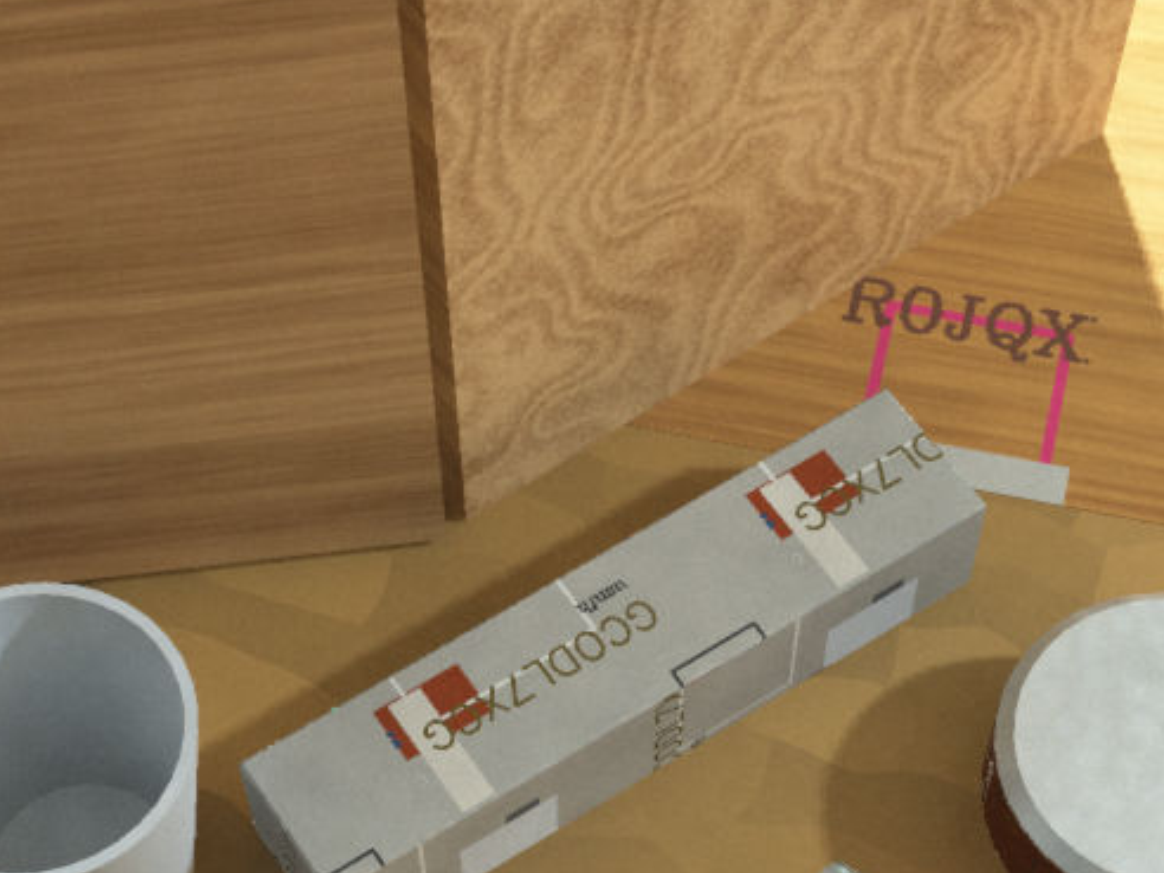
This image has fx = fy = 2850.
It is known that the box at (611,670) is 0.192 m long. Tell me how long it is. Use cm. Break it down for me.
Real size ≈ 19.2 cm (your figure)
There's nothing to calculate: the length is 19.2 cm.
